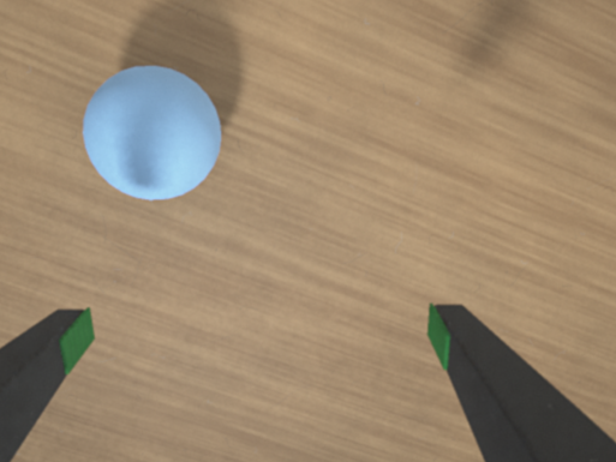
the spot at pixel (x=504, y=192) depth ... 17.8 centimeters
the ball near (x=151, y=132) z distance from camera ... 12.8 centimeters
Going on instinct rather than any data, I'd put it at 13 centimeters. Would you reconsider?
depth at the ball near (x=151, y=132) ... 12.8 centimeters
